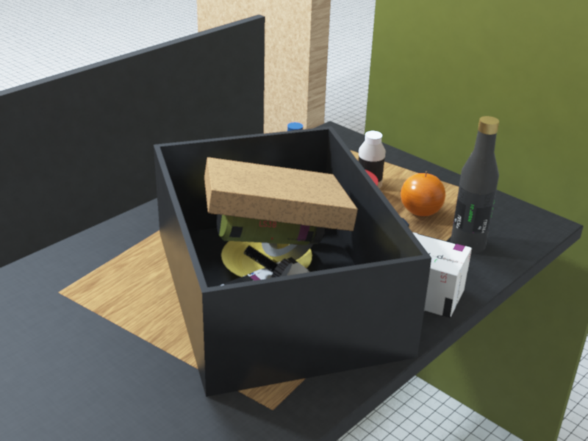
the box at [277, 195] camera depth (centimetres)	110.3
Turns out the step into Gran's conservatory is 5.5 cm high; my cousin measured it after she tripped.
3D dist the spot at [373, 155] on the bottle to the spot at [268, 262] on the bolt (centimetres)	43.9
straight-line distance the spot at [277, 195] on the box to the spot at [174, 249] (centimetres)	19.2
